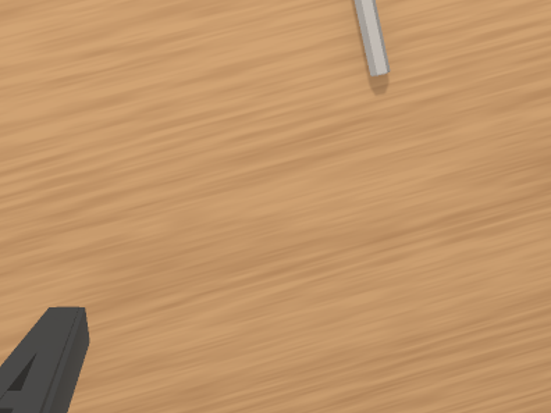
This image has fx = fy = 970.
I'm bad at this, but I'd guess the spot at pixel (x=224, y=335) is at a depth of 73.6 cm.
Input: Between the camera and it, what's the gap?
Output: 28.5 cm
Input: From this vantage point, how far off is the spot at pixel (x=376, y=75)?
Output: 27.3 cm
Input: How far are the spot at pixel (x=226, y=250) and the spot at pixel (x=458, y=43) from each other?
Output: 9 cm
